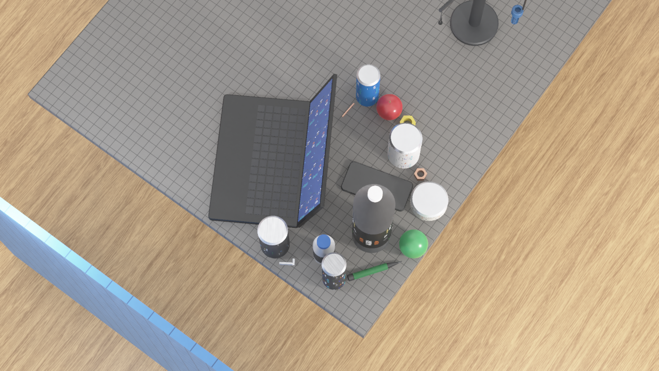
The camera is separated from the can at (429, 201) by 2.89 m.
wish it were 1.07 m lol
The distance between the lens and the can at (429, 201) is 2.89 m.
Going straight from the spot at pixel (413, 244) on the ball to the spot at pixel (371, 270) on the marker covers 0.11 m.
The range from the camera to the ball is 2.84 m.
